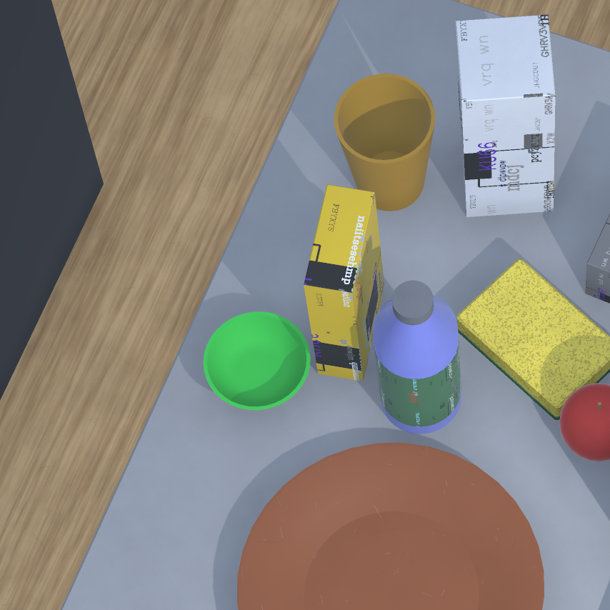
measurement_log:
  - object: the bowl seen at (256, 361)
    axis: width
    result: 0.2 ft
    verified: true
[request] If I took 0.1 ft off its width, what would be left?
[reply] 0.1 ft
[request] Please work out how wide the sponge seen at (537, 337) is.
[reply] 0.2 ft
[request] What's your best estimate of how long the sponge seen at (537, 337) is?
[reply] 0.3 ft
